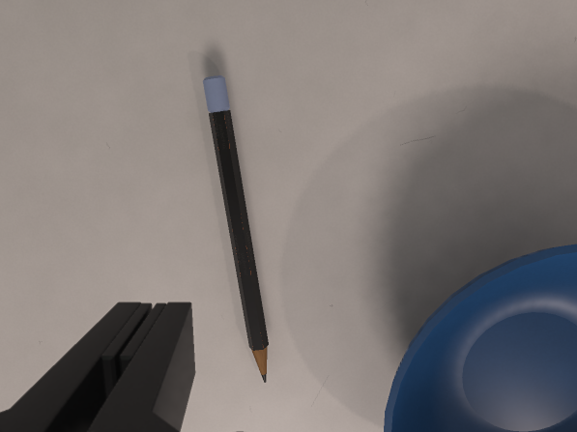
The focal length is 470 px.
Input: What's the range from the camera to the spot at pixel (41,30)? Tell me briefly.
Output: Approximately 186 mm.
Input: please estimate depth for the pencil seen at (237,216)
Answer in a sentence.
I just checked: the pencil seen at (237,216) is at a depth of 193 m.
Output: Roughly 193 mm. The 193 m figure must have the wrong number or unit.
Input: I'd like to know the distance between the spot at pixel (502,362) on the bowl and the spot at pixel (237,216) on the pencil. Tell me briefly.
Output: ~136 mm
